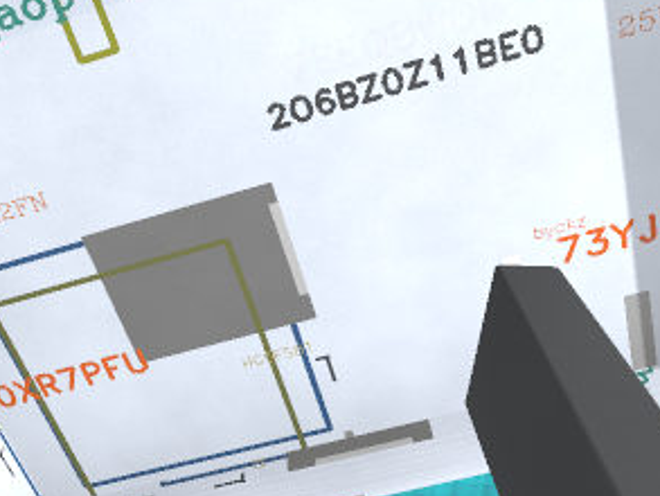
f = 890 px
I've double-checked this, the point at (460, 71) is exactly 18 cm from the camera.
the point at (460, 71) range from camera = 18 cm
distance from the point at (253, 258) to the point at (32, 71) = 6 cm
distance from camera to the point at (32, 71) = 17 cm
